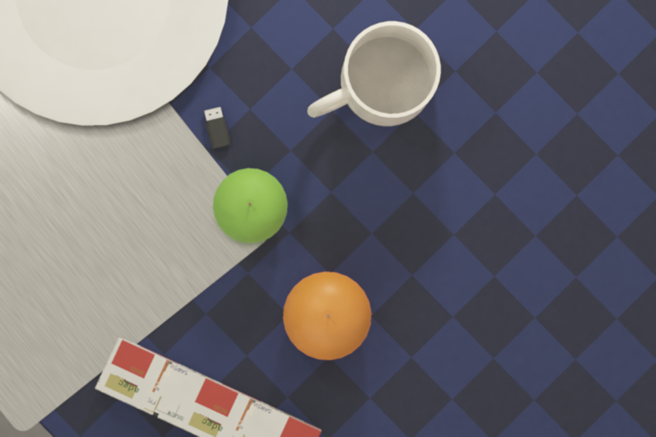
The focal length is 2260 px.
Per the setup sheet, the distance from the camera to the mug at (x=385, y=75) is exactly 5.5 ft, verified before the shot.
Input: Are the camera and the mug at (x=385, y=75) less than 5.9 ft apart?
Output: Yes
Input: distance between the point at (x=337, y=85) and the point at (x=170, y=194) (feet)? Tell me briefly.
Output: 0.5 ft
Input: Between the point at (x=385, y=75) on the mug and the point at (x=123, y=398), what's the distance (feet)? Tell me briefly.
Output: 1 ft
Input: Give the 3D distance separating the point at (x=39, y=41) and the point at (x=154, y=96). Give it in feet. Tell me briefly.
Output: It comes to 0.3 ft.
